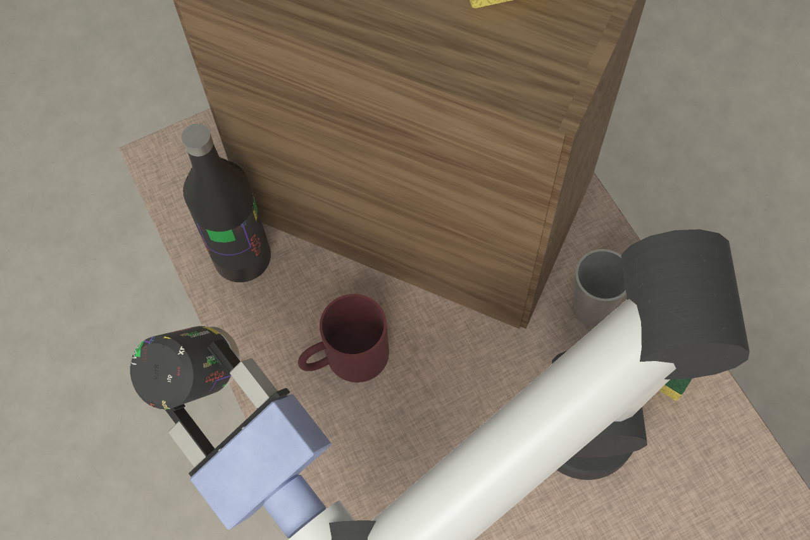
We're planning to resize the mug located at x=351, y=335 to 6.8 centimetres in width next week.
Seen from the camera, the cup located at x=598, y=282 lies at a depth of 130.6 centimetres.
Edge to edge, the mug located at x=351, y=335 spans 8.6 centimetres.
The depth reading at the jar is 93.9 centimetres.
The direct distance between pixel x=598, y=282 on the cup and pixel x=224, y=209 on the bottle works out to 47.5 centimetres.
